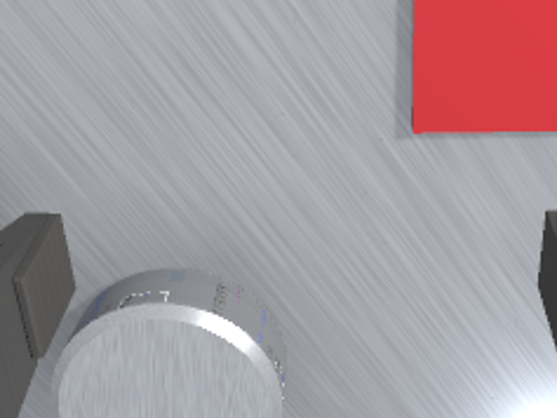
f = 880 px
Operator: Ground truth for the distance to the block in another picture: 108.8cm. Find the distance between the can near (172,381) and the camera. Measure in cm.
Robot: 32.6
